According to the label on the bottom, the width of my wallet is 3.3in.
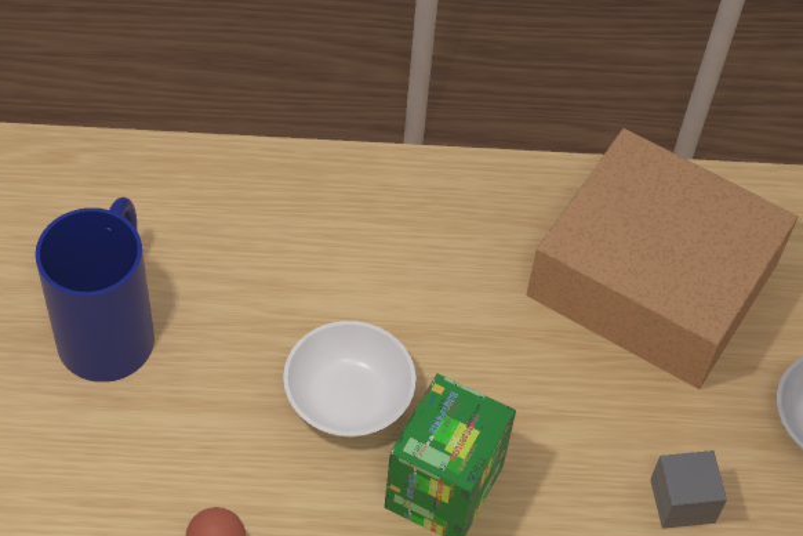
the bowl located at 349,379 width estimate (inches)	3.5
